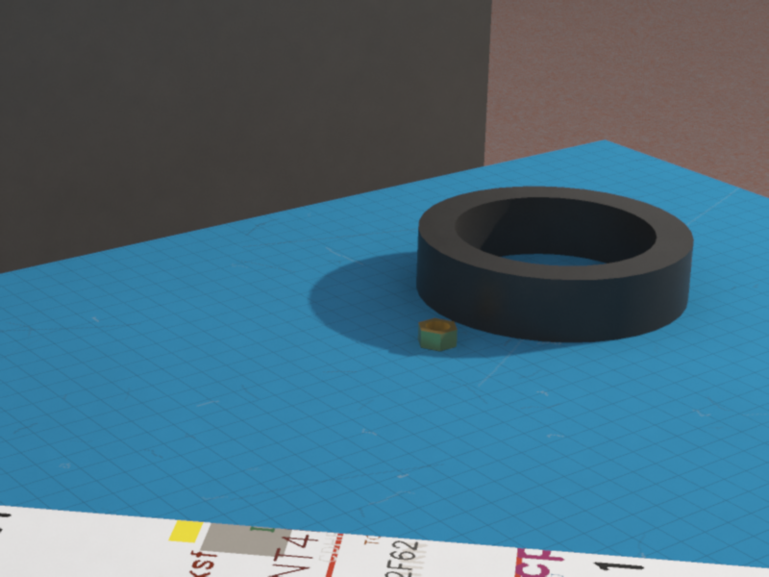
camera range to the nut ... 656 mm
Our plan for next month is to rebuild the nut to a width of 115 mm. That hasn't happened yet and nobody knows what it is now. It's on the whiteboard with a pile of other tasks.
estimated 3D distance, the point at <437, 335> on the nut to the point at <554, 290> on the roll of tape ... 44 mm
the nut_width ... 13 mm
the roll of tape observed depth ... 661 mm
